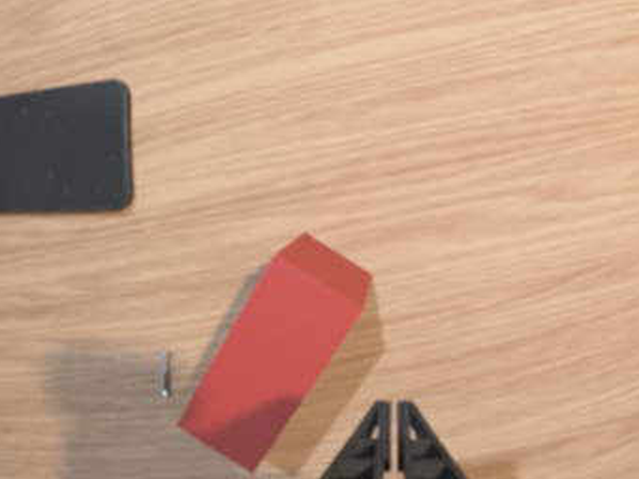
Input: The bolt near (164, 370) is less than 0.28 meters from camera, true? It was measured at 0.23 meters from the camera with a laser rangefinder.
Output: yes
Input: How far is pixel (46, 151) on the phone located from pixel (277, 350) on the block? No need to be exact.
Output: 0.15 meters
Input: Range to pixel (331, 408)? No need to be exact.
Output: 0.22 meters
